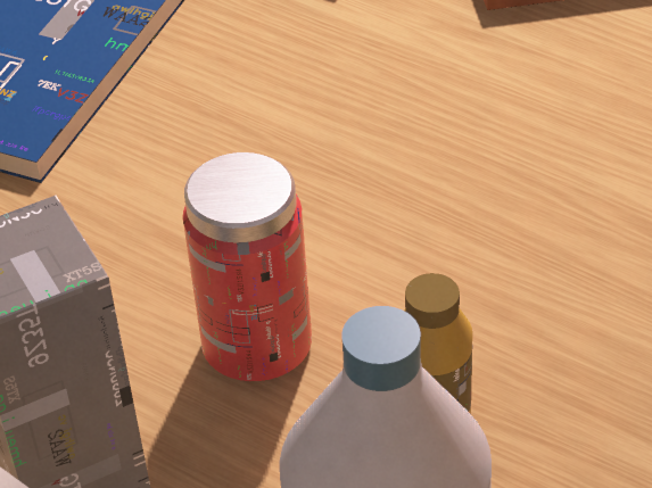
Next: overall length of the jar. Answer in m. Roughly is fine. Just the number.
0.14
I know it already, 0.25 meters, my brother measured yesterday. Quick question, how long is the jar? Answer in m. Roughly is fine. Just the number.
0.25
